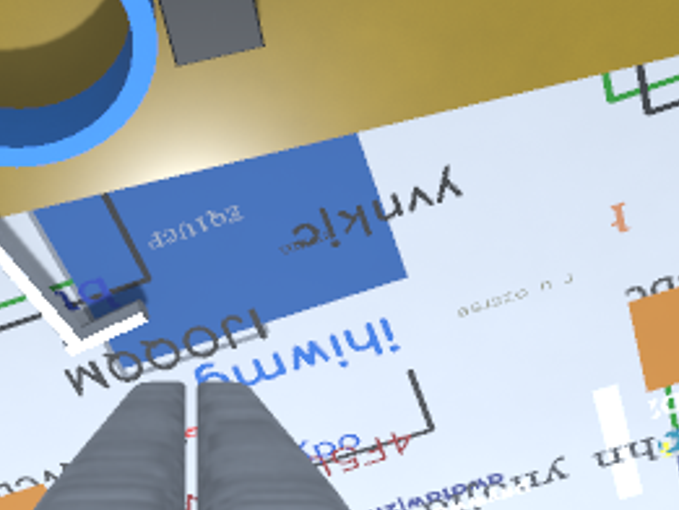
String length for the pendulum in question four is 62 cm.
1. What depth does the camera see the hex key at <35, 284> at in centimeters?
48 cm.
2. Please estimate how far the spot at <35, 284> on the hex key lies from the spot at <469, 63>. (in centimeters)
18 cm.
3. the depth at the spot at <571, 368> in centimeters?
56 cm.
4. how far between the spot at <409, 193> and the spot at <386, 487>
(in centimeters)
17 cm.
